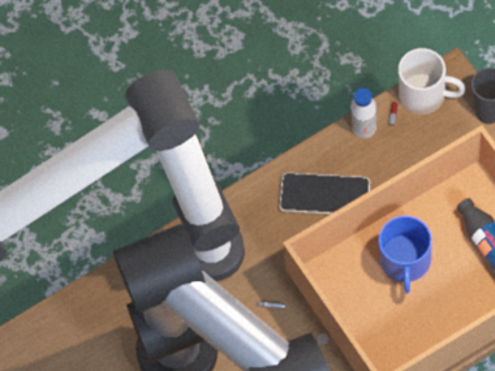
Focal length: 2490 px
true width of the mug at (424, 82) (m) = 0.1
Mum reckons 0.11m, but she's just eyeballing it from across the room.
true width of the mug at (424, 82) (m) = 0.1
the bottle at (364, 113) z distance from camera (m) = 4.28
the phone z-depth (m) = 4.31
